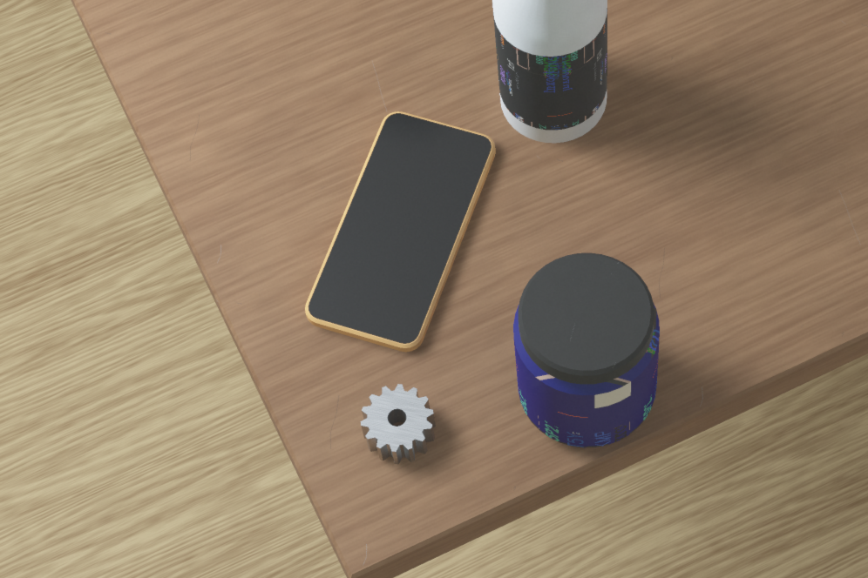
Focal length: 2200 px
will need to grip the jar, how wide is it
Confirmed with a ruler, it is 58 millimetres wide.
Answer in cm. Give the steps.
Actual size ≈ 5.8 cm (given)
There's nothing to calculate: the width is 5.8 cm.
